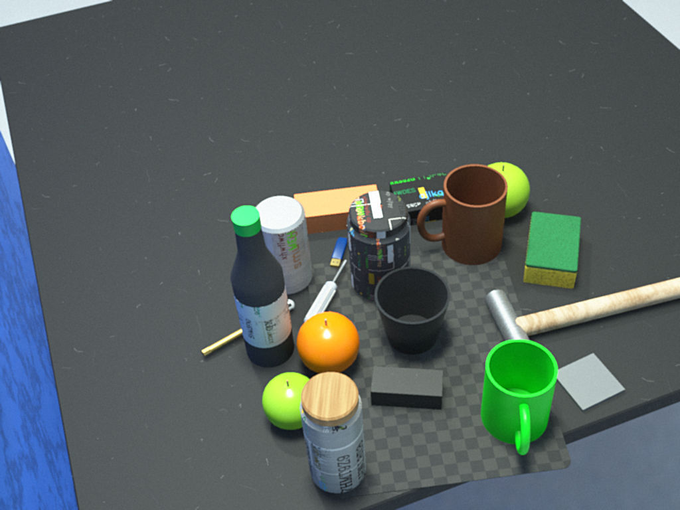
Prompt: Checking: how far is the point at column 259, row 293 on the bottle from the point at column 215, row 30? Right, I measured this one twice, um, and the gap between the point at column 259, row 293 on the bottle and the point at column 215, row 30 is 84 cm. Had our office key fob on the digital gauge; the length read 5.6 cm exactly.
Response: 84 cm

